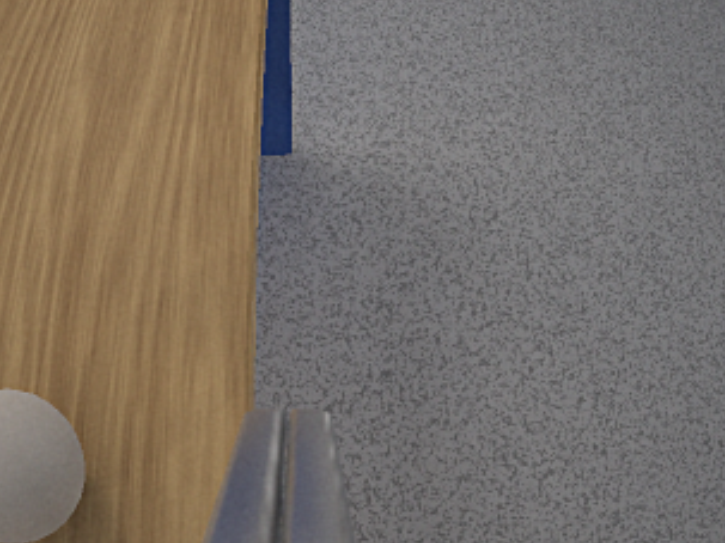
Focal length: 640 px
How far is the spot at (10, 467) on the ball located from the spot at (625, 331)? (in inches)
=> About 47.8 inches, straight-line.
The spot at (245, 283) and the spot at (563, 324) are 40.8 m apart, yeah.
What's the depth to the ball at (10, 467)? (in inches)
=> The depth is 6.9 inches.
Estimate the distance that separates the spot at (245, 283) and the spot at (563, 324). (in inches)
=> 40.8 m can't be right. It looks like about 40.8 inches.
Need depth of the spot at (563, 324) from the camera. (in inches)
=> It's 47.4 inches away.
